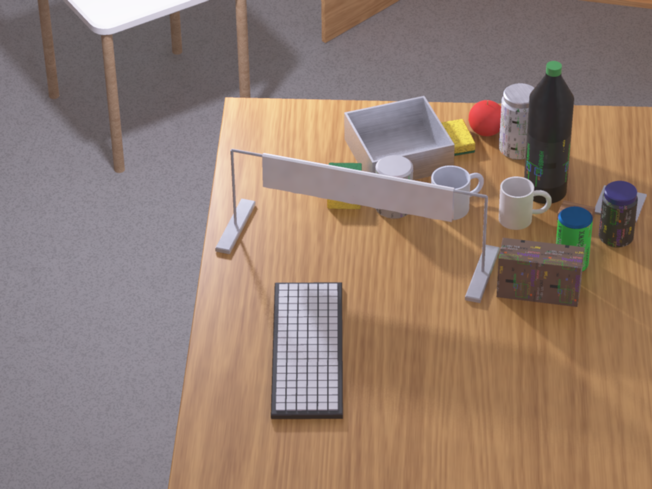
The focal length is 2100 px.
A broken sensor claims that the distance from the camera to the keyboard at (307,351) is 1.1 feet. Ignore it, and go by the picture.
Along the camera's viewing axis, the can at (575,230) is 13.1 feet out.
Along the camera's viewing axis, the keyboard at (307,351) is 12.8 feet out.
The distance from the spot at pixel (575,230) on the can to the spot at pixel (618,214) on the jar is 0.4 feet.
